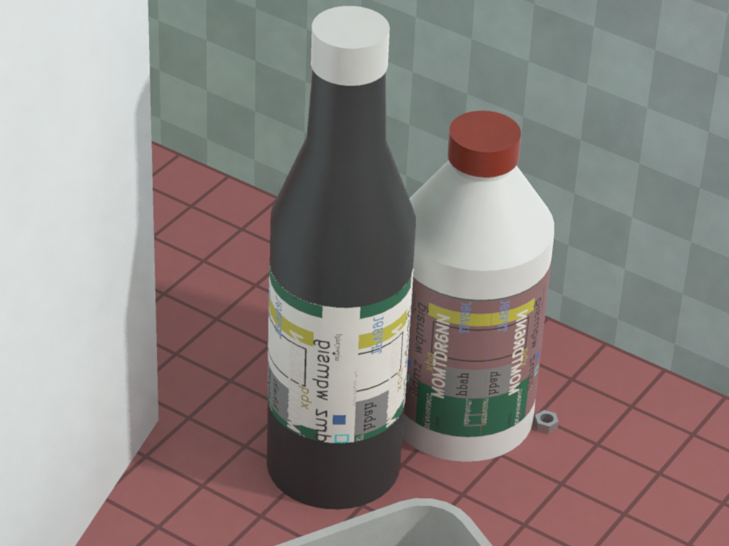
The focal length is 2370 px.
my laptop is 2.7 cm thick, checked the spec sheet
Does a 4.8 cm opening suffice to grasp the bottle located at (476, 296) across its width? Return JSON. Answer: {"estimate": false}
